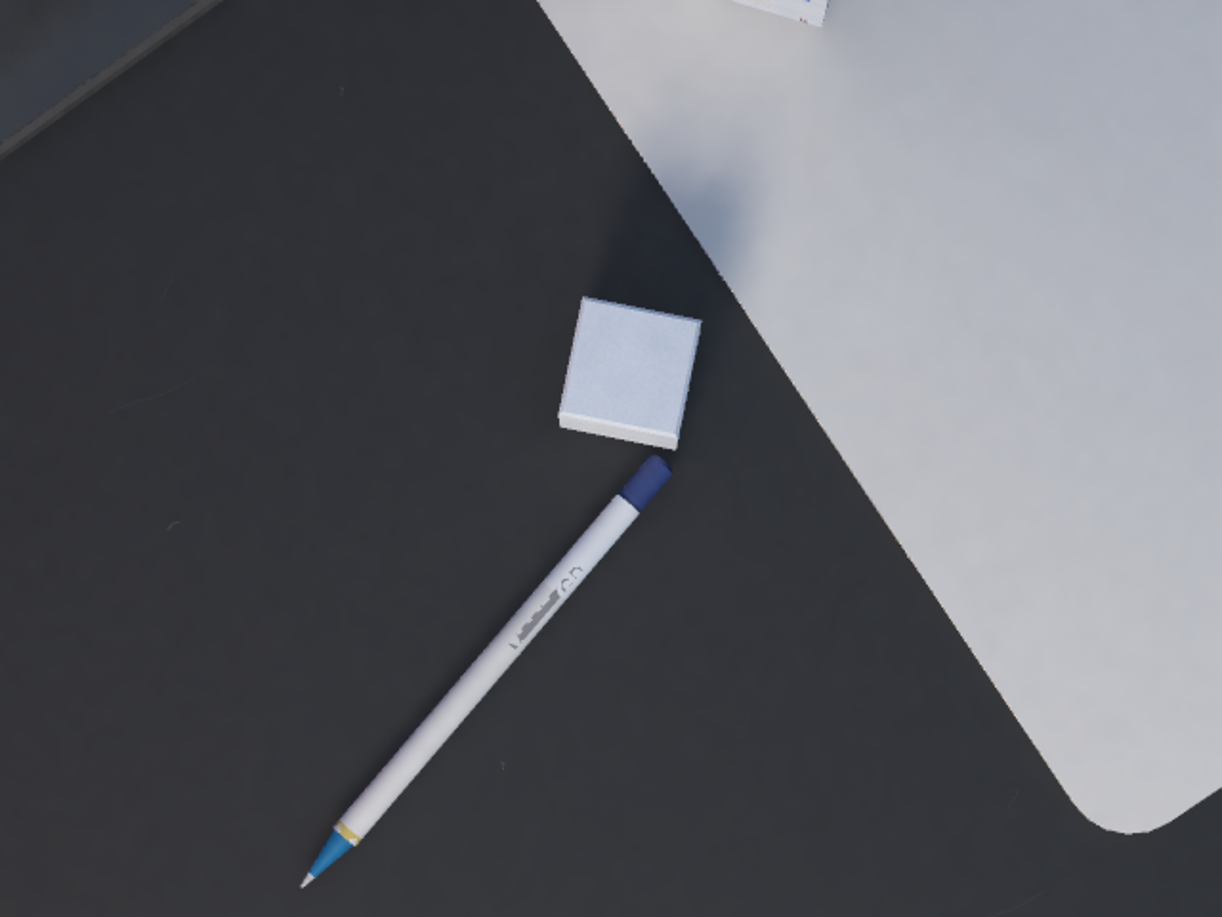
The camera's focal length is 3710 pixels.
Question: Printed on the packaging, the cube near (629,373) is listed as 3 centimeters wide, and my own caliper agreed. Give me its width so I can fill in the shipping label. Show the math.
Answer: Real span ~ 3.0 cm (from the question)
No estimate is needed, so the answer is 3.0 cm.
